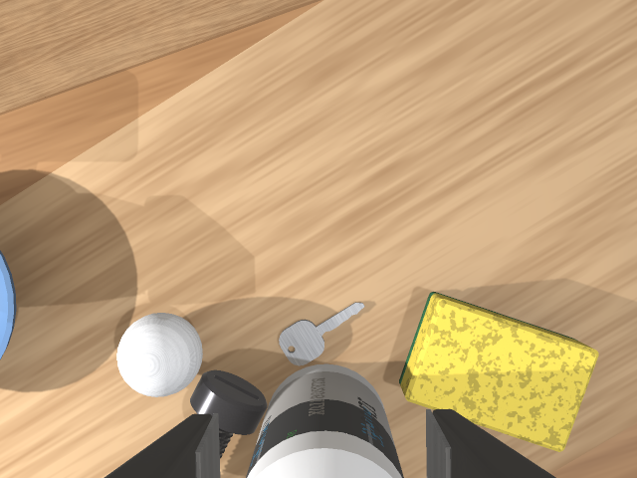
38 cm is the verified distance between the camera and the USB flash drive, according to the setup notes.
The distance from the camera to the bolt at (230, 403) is 28.2 cm.
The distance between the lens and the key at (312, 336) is 31.5 cm.
